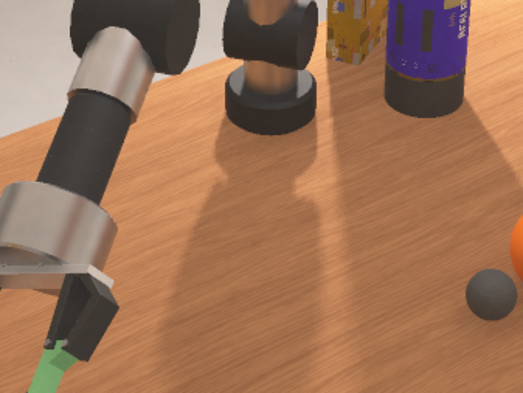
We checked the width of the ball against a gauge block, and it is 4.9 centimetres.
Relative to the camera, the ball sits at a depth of 150.6 centimetres.
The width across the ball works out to 4.9 centimetres.
